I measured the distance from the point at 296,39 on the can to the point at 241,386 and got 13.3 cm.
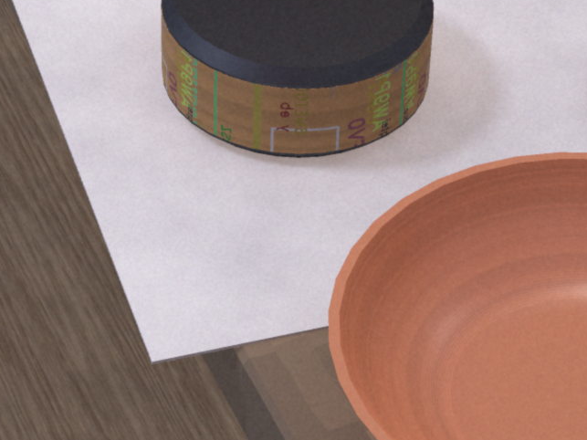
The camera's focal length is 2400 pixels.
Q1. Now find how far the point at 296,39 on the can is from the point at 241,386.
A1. 13.3 cm

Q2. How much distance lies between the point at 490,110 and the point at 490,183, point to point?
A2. 8.6 cm

